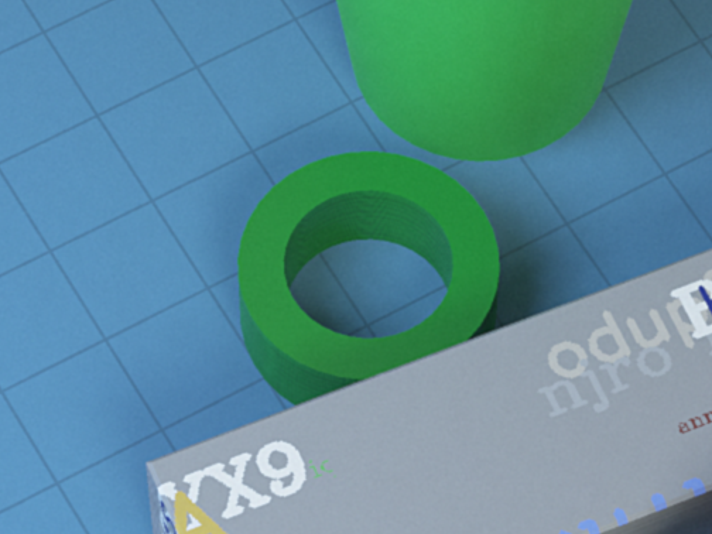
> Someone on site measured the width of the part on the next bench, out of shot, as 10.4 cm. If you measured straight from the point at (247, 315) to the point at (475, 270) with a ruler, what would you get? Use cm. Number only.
4.4
